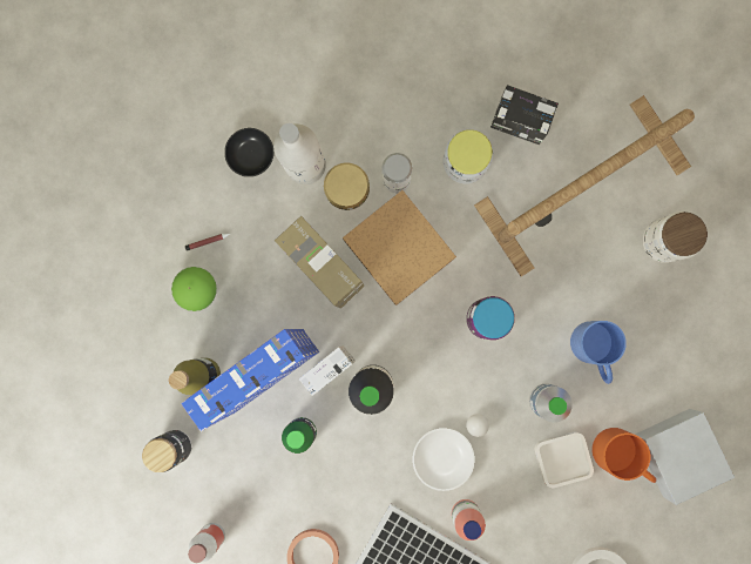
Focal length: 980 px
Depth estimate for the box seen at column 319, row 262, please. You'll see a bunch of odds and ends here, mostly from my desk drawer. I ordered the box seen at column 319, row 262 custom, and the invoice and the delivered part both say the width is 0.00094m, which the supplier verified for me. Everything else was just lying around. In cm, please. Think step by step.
0.00094m can't be right, so I'll go by the picture.
Actual span ≈ 6.0 cm
Endpoints: (306, 275), (333, 250)
Span in the image = √((333 - 306)² + (275 - 250)²) = 37 px
Distance = focal length · actual span / span in the image = 980 · 6.0 / 37 = 158.9 cm
